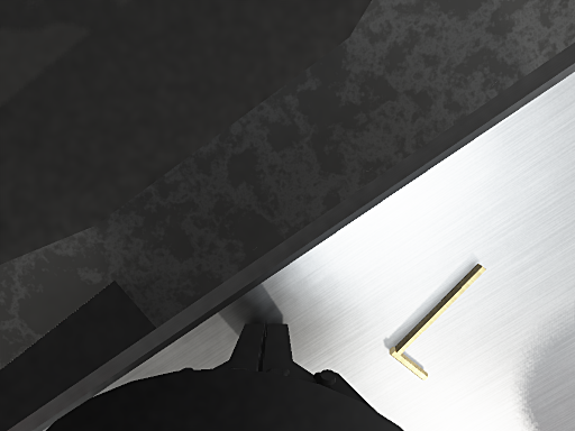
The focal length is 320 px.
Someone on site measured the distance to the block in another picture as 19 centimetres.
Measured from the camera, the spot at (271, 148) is 83 centimetres away.
